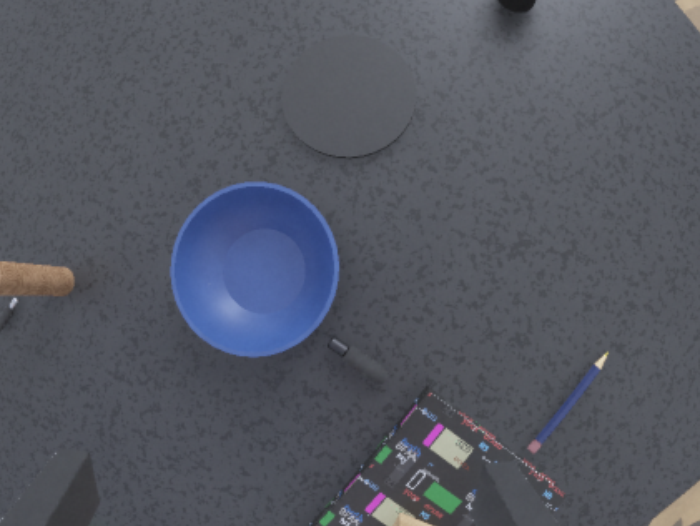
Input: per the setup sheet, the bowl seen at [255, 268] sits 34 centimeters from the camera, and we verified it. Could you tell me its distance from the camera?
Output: 34 centimeters.
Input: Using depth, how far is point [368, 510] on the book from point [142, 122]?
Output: About 33.5 centimeters.
